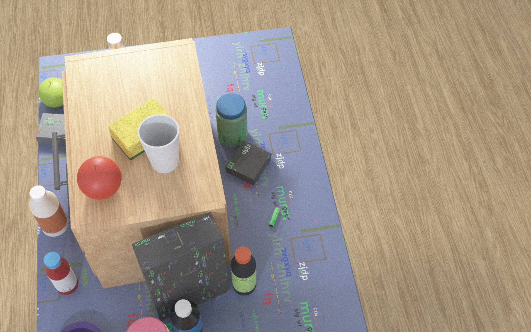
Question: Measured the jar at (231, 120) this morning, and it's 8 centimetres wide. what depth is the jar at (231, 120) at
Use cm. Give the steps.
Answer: Physical size = 8.0 cm, as given
Edges: (216, 121), (247, 118)
Size in the image = sqrt((247 - 216)^2 + (121 - 118)^2) = 31 px
Focal length ≈ 700 px
Depth = focal length * physical size / size in the image = 700 * 8.0 / 31 = 180.6 cm
